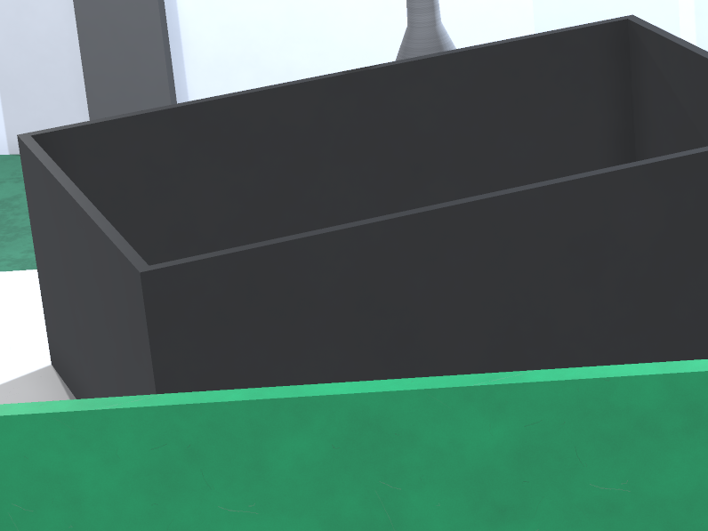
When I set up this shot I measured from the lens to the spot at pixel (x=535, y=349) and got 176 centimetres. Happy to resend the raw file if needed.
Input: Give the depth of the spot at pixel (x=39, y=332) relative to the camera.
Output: About 208 centimetres.
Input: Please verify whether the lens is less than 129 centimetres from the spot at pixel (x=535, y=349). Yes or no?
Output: No.
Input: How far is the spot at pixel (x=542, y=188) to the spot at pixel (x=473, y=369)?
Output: About 13 centimetres.
